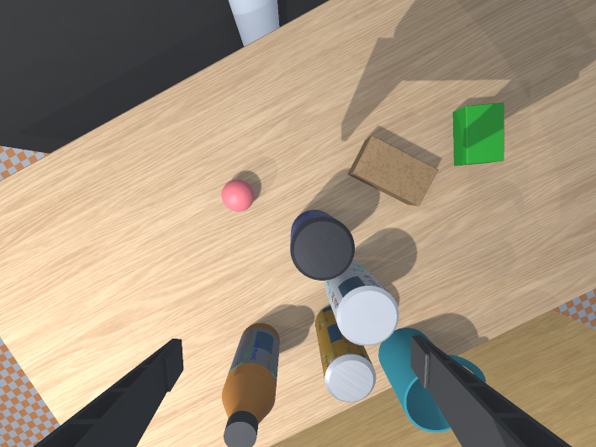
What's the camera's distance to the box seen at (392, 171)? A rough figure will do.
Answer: 14 inches
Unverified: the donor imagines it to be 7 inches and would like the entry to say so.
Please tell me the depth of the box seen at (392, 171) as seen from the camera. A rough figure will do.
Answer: 14 inches
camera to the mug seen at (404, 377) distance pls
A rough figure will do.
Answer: 14 inches
